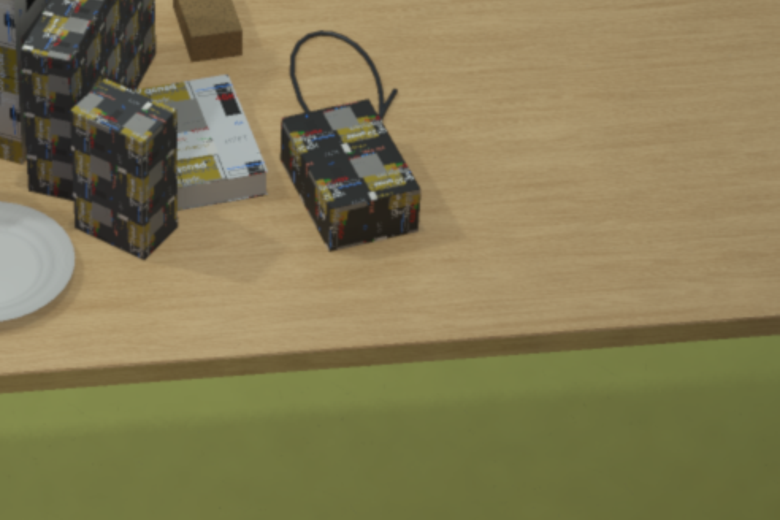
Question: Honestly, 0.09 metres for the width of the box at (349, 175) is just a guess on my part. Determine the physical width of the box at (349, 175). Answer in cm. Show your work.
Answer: Distance ≈ 303.5 cm
Edges: (301, 200), (396, 149)
Apparent size = √((396 - 301)² + (200 - 149)²) = 108 px
Focal length ≈ 2840 px
True size = distance · apparent size / focal length = 303.5 · 108 / 2840 = 11.5 cm
